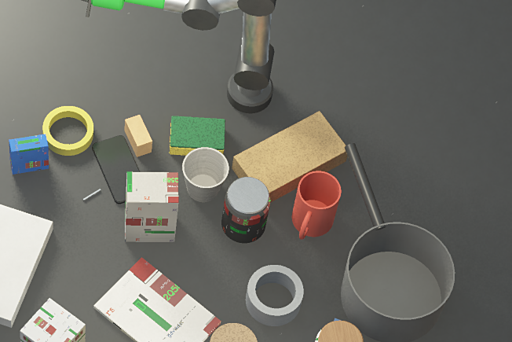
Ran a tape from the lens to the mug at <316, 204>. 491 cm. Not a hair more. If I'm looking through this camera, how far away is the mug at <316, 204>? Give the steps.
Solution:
Distance from the camera ≈ 491.0 cm (from the question)
There's nothing to calculate: the depth is 491.0 cm.
